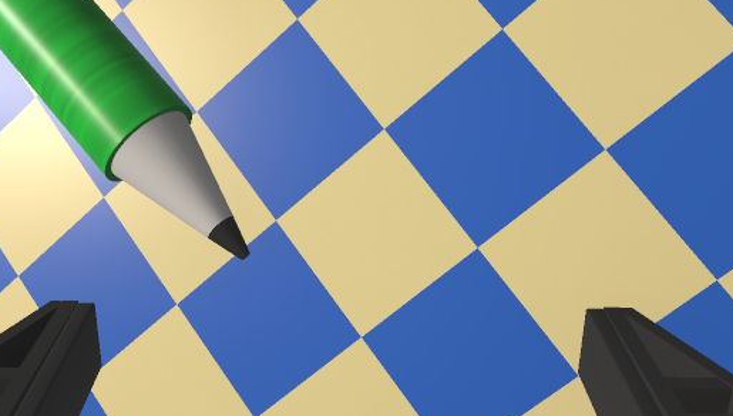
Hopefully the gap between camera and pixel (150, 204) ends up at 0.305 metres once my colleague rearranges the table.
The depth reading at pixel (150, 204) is 0.138 metres.
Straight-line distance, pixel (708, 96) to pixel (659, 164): 0.011 metres.
